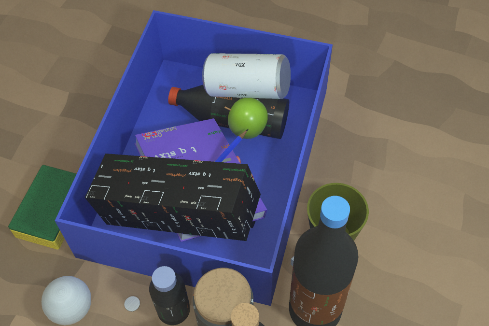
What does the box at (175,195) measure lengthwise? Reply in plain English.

The true length of the box at (175,195), not its pixel size, is 22.6 centimetres.

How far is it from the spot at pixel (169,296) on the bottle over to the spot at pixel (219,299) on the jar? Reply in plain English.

Going straight from the spot at pixel (169,296) on the bottle to the spot at pixel (219,299) on the jar covers 7.8 centimetres.

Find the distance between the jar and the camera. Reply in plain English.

Along the camera's viewing axis, the jar is 83.3 centimetres out.

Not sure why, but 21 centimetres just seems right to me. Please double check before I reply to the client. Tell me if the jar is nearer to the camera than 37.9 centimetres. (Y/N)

N

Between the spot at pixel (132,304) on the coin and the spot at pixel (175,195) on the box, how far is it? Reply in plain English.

The vector from the spot at pixel (175,195) on the box to the spot at pixel (132,304) on the coin has a length of 20.3 centimetres.

